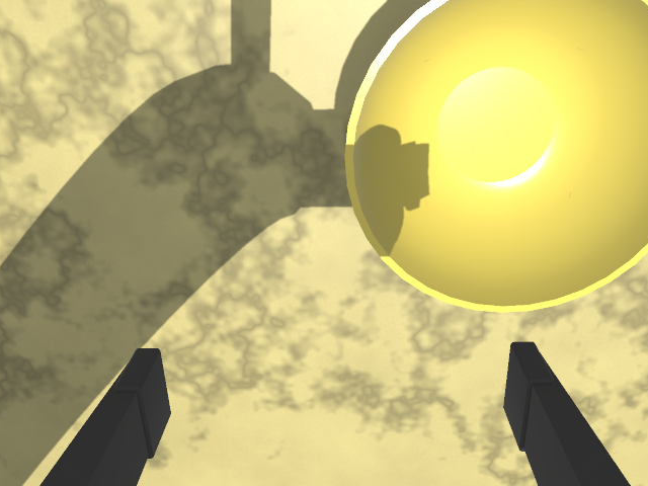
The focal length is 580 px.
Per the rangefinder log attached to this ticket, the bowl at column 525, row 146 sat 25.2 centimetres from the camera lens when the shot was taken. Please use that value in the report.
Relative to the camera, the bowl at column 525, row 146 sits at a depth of 25.2 centimetres.
